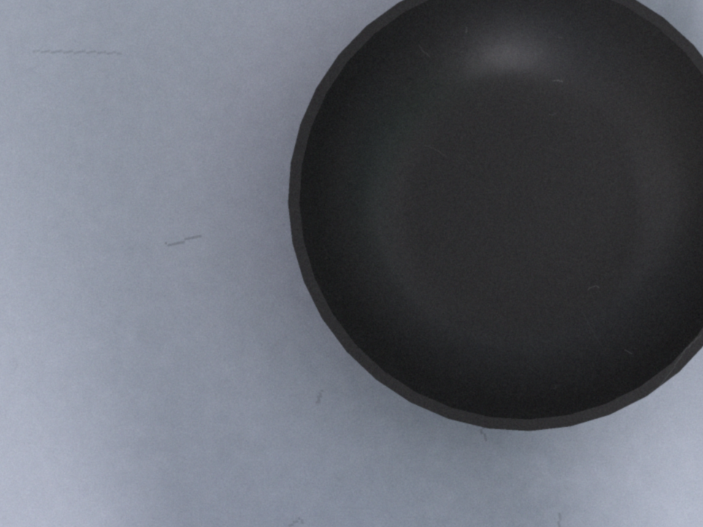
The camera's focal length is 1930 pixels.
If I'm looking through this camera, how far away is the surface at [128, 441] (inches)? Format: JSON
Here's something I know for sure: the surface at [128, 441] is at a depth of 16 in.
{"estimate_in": 16}
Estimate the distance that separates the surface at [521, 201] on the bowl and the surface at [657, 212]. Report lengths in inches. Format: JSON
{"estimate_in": 1.1}
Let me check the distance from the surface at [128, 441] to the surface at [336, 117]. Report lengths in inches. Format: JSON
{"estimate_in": 3.2}
